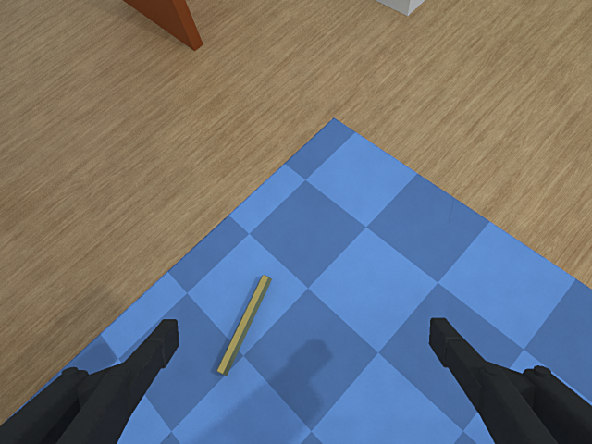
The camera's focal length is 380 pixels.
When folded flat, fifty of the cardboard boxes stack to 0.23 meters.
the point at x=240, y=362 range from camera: 0.217 meters
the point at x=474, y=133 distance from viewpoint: 1.144 meters
